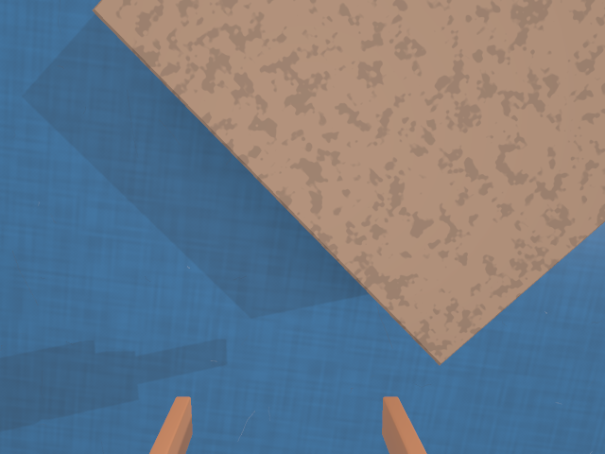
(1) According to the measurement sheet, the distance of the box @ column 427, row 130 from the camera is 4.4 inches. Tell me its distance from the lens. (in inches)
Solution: 4.4 inches
